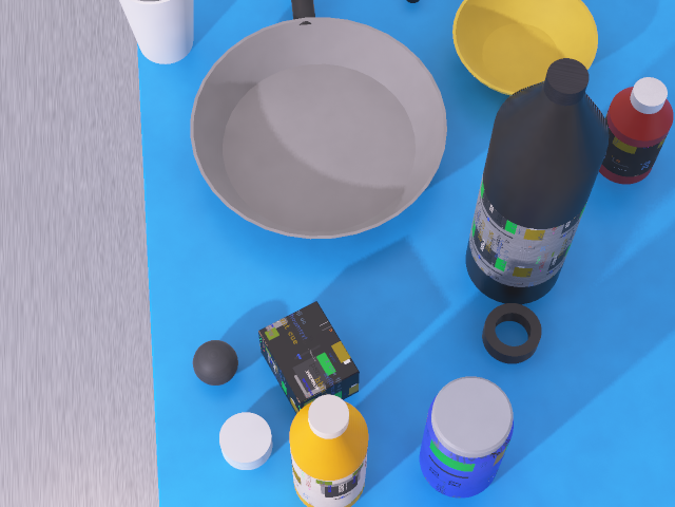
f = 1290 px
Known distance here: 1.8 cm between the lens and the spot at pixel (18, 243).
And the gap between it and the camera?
It looks closer to 205.2 cm, so I'd double-check that 1.8 cm.

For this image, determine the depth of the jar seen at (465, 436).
Approximately 99.1 cm.

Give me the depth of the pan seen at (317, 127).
Depth: 125.4 cm.

